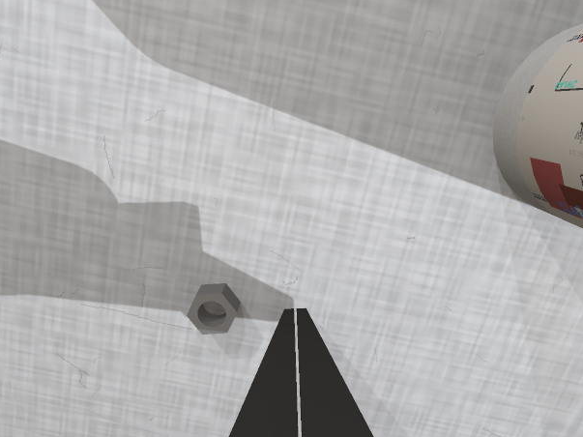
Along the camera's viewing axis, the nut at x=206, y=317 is 14.8 centimeters out.
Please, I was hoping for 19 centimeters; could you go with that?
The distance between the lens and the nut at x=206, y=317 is 14.8 centimeters.
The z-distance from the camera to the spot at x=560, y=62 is 10.4 centimeters.
